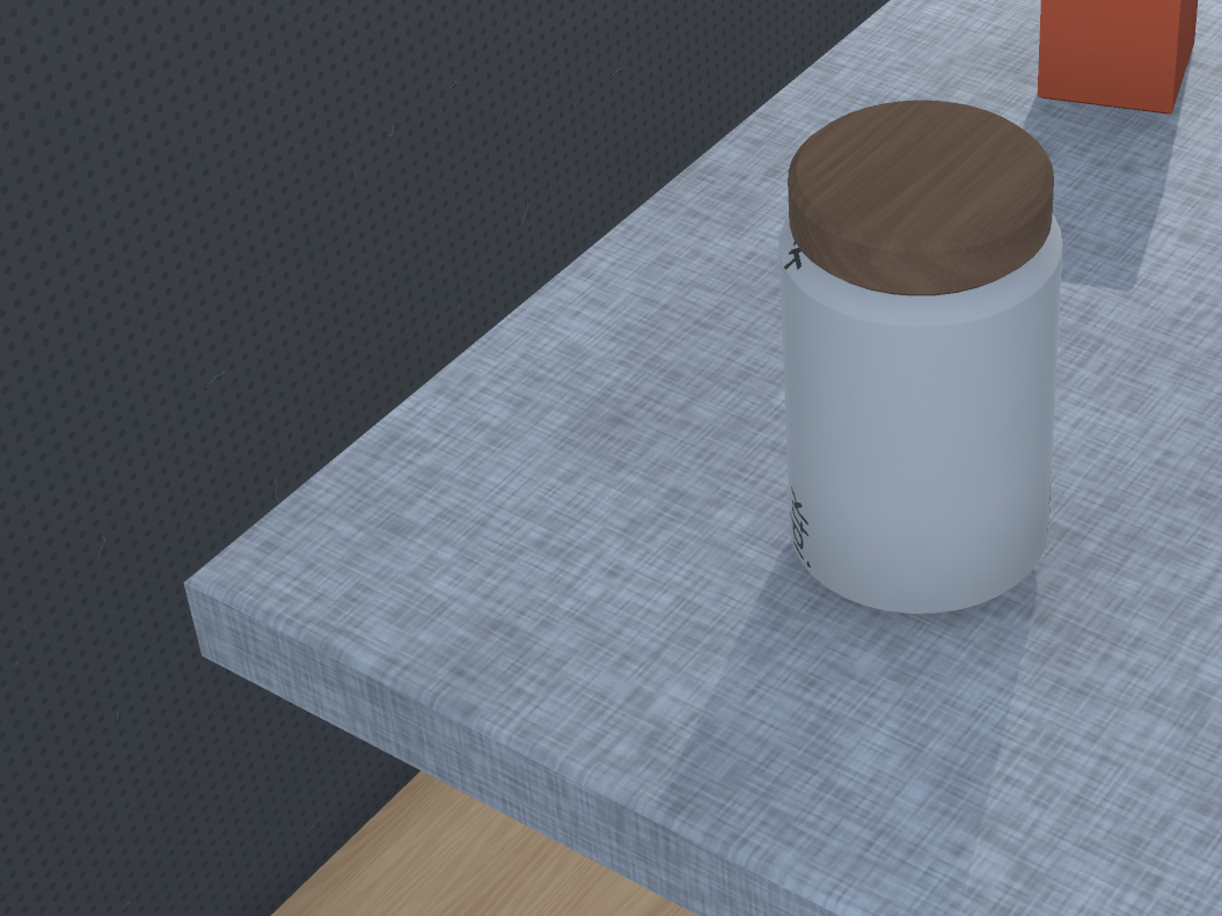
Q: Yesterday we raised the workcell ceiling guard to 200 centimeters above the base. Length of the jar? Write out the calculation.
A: Distance from the camera ≈ 60.2 cm
Opposite edges: (920, 101), (920, 613)
Size in pixels = 613 - 101 = 512 px
Focal length ≈ 2570 px
True size = distance from the camera · size in pixels / focal length = 60.2 · 512 / 2570 = 12.0 cm
